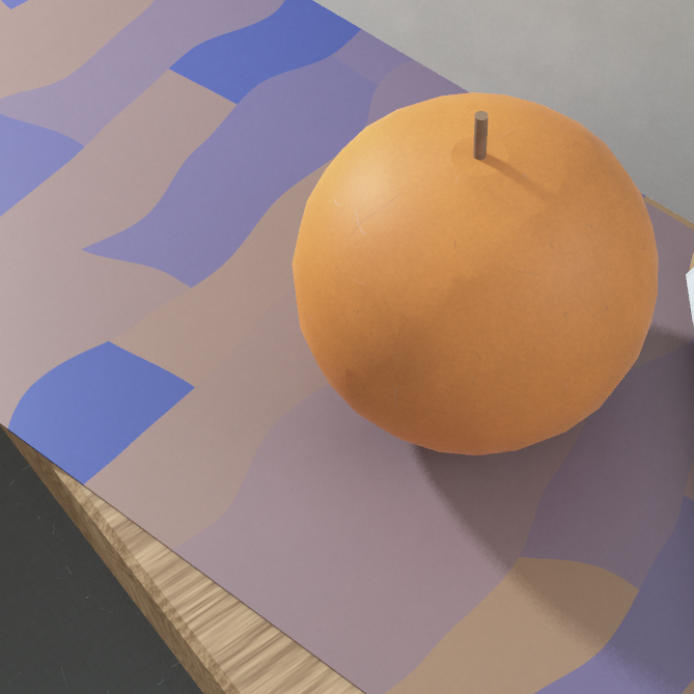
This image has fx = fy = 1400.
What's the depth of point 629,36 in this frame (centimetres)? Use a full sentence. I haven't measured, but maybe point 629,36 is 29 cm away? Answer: Along the camera's viewing axis, point 629,36 is 32.2 cm out.
